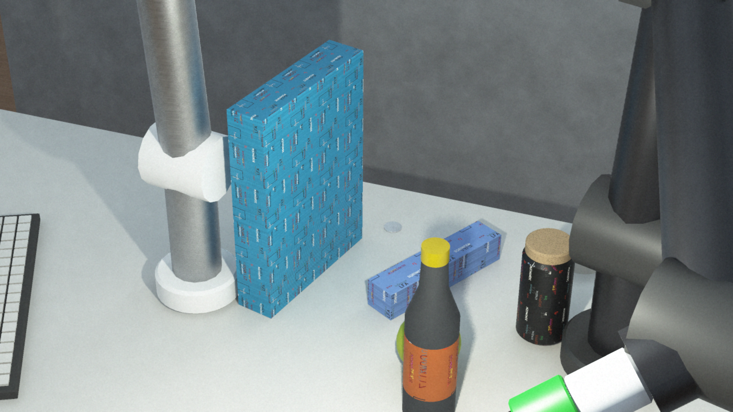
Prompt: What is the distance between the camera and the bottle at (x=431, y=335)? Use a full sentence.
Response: The z-distance from the camera to the bottle at (x=431, y=335) is 142 centimeters.

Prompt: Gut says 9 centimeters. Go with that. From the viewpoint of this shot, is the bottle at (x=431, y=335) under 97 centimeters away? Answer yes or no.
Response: no

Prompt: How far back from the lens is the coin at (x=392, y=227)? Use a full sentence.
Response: The camera depth at the coin at (x=392, y=227) is 181 centimeters.

